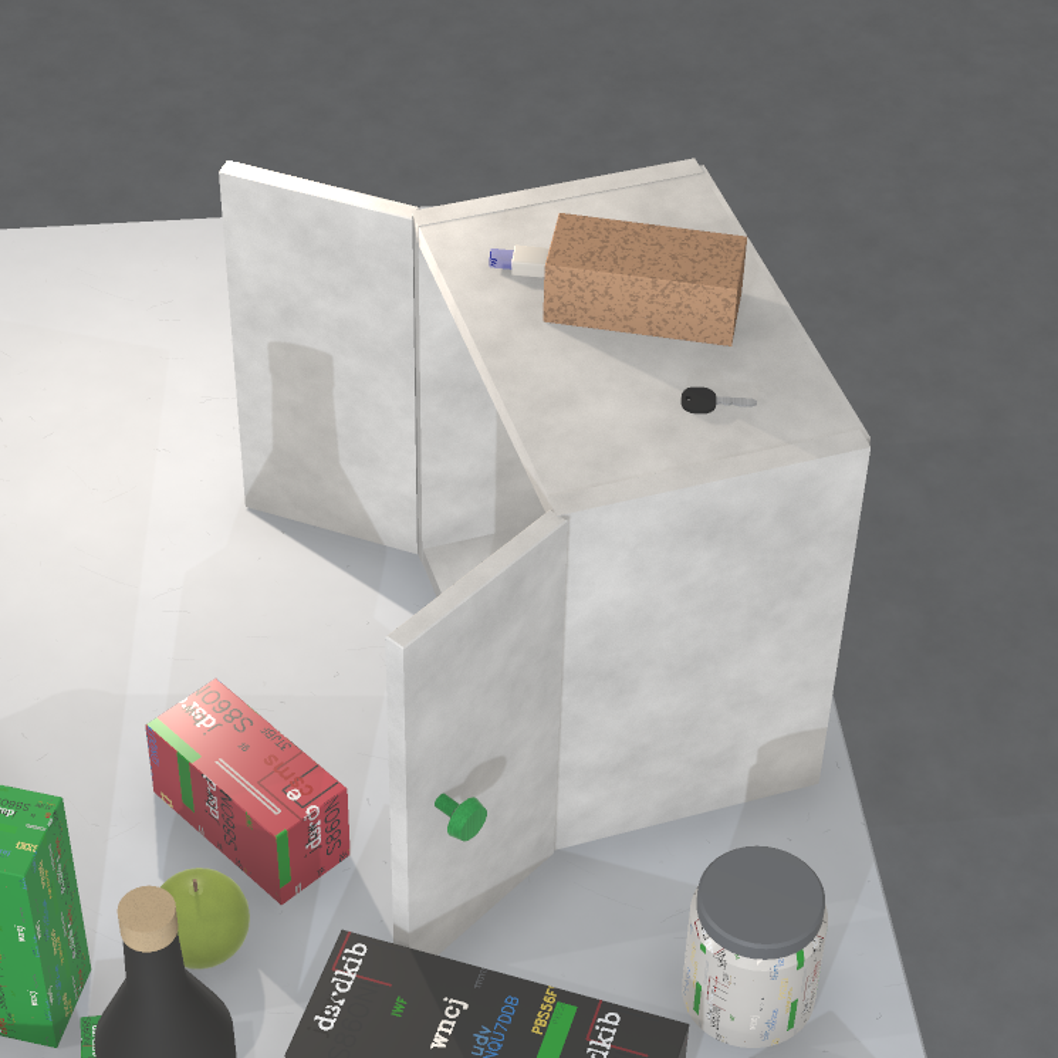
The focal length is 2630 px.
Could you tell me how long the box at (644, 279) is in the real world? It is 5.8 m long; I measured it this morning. About 0.12 m, going by the photo. Is 5.8 m a typo?
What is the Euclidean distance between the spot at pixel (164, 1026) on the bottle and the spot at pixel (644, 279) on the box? Looks like 0.55 m.
